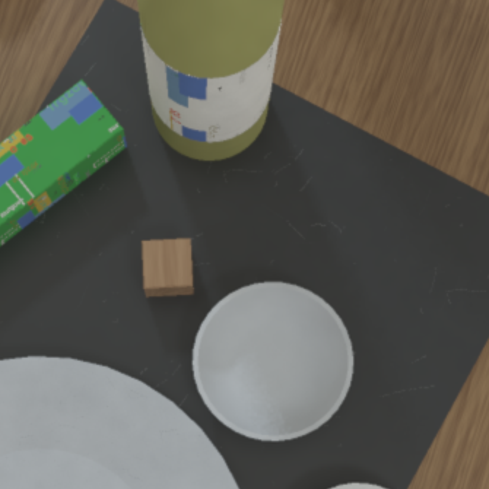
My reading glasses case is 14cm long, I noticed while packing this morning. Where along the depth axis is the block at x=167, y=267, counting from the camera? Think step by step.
Physical size: about 3.0 cm
Edge pixels: (144, 268), (192, 266)
Apparent size = sqrt((192 - 144)^2 + (268 - 266)^2) = 48 px
Focal length: about 1190 px
Depth = focal length * physical size / apparent size = 1190 * 3.0 / 48 = 74.4 cm
